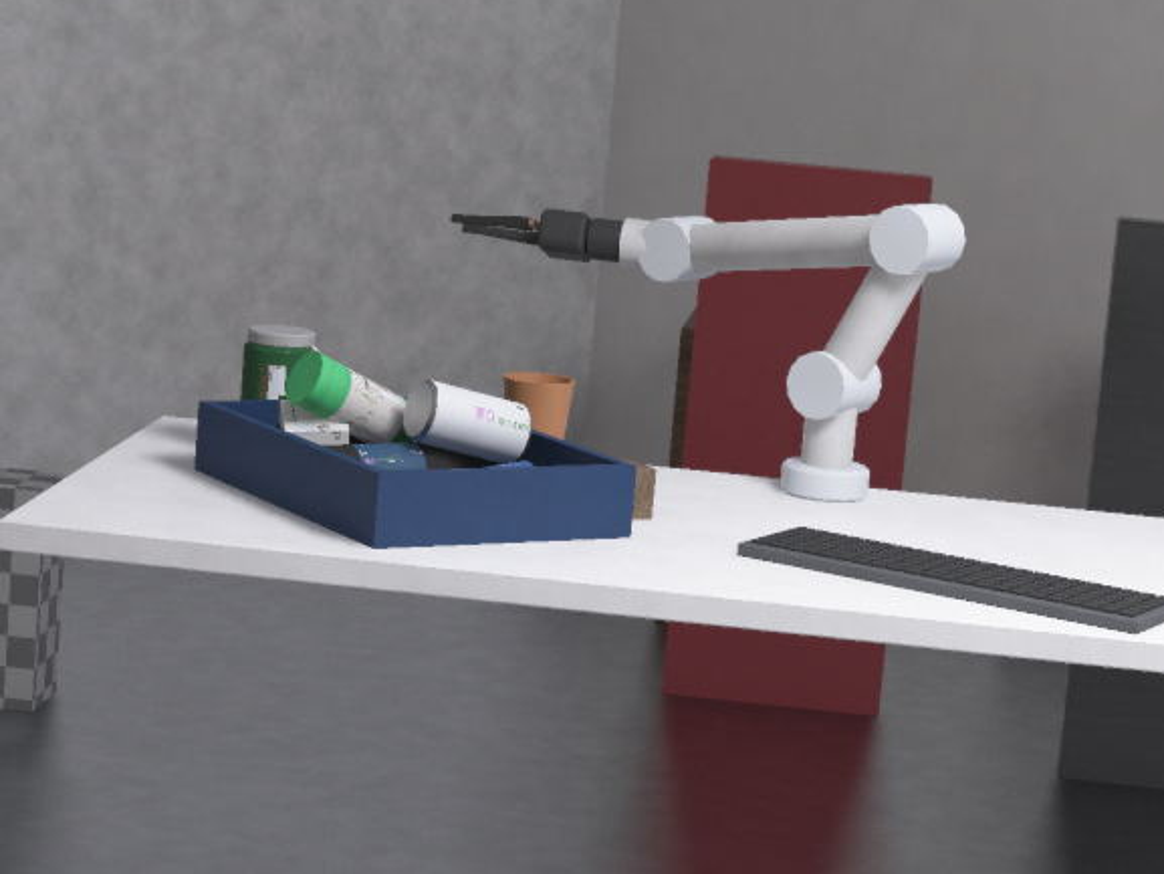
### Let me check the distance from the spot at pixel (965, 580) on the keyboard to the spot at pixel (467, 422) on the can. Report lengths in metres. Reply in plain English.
It's about 0.56 m.

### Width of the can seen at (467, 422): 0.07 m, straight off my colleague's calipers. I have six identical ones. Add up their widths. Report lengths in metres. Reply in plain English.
That comes to 0.42 m.

